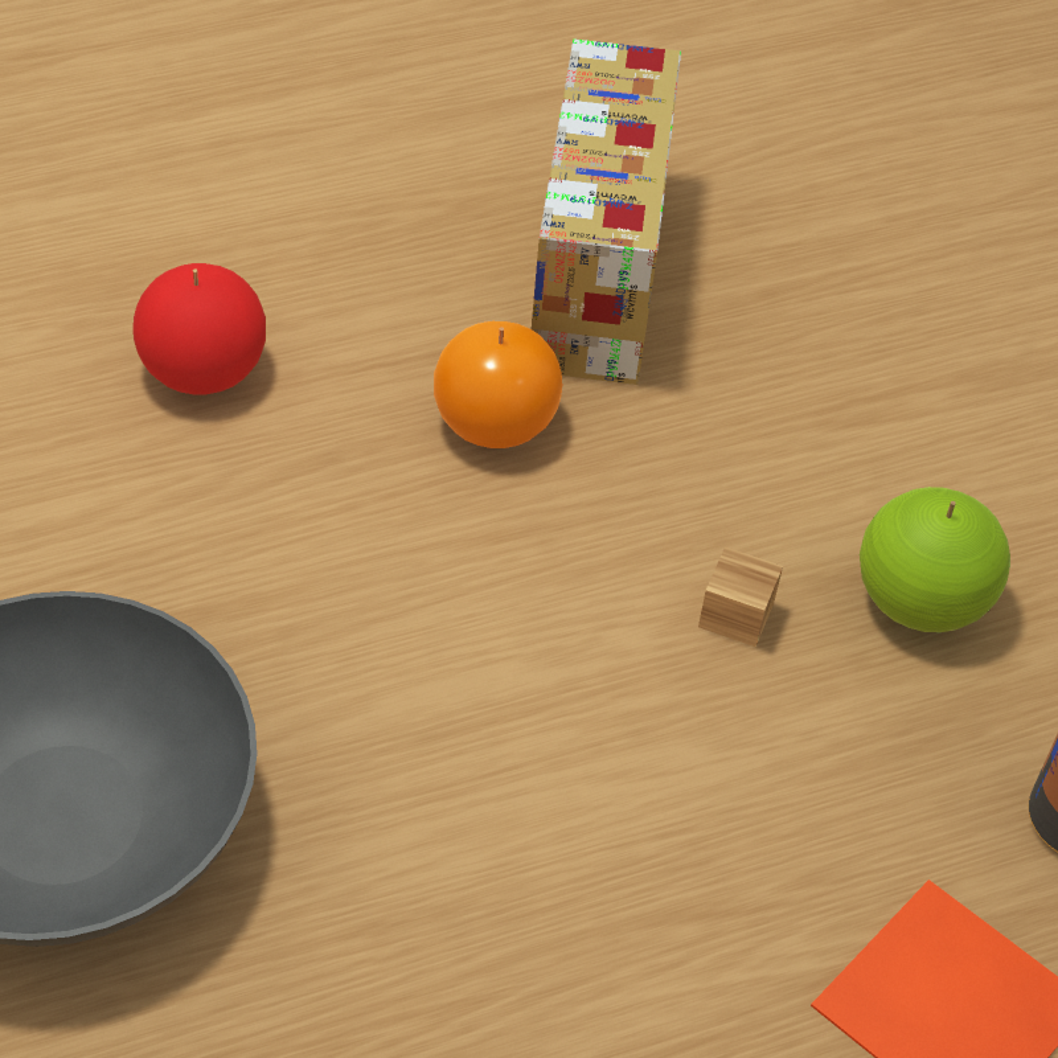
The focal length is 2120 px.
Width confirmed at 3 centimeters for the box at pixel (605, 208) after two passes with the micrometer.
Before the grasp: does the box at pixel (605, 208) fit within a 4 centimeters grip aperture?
yes
